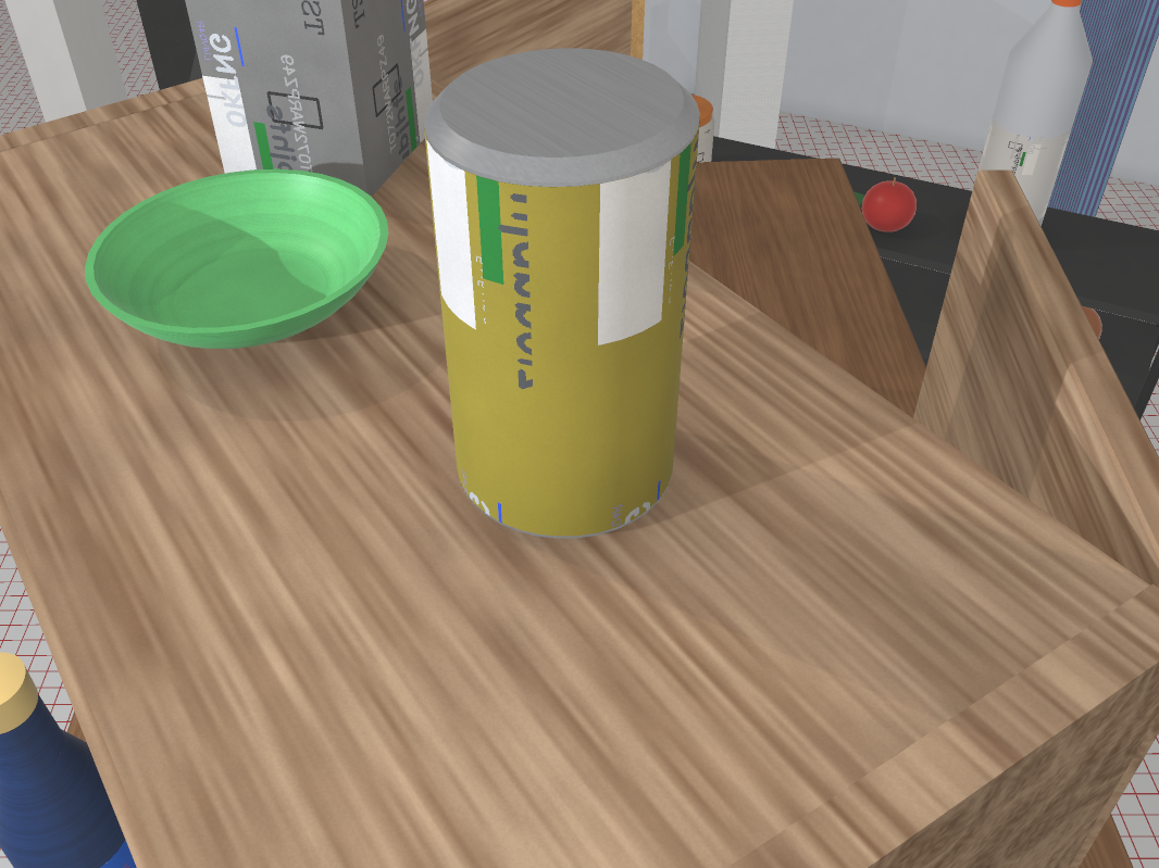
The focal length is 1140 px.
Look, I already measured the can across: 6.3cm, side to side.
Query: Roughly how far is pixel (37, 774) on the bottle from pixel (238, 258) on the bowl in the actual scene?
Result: 24.5cm.
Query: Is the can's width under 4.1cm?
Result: No.
